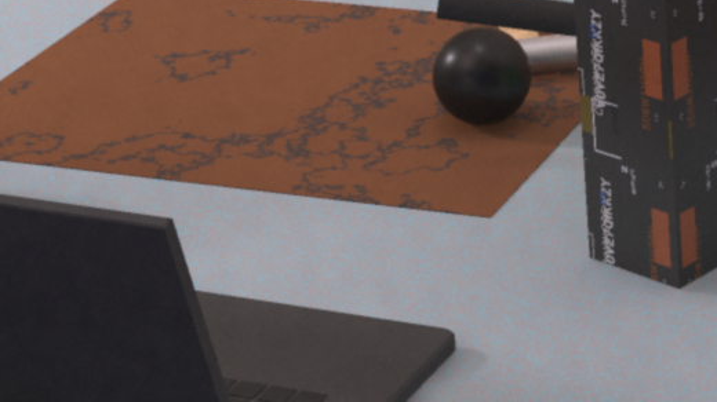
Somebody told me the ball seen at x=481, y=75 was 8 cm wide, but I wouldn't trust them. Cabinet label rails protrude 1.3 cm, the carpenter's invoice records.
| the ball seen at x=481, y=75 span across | 7 cm |
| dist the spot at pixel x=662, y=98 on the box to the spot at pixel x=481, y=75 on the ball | 27 cm |
